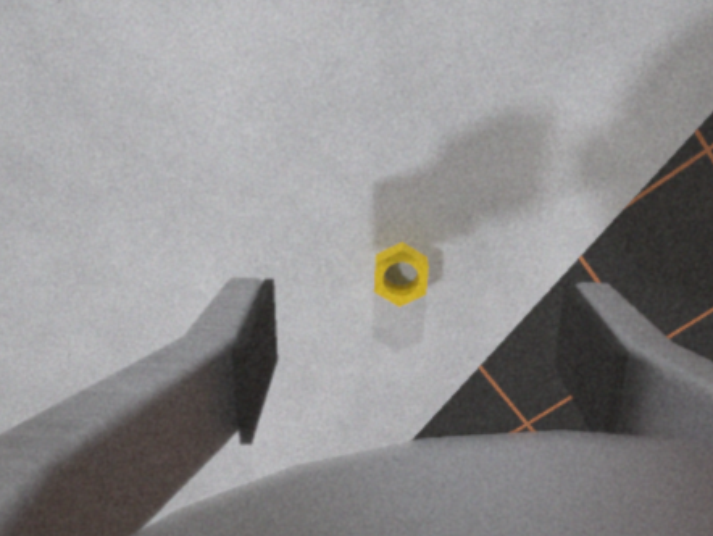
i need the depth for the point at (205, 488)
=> 21.9 cm
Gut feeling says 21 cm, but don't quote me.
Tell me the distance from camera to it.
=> 21.9 cm
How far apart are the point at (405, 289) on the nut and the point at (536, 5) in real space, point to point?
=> 8.8 cm
